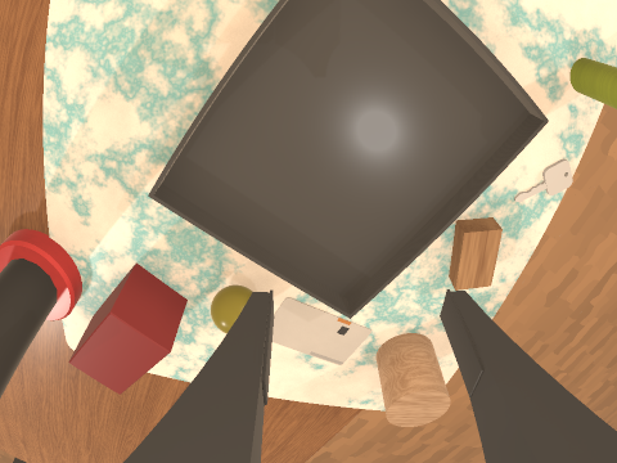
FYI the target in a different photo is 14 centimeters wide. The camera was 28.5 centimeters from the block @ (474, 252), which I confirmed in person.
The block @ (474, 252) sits 28.5 centimeters from the camera.
